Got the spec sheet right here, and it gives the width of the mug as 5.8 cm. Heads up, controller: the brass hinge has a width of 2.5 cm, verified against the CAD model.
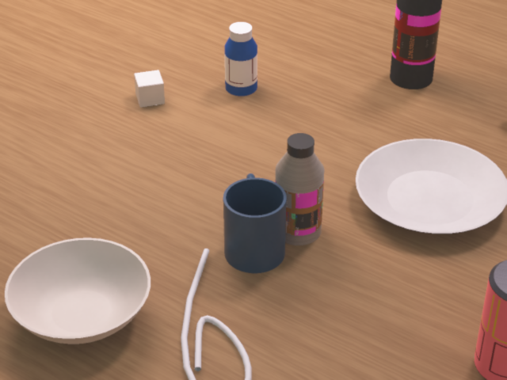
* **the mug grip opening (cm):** 5.8
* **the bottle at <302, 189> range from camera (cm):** 104.2
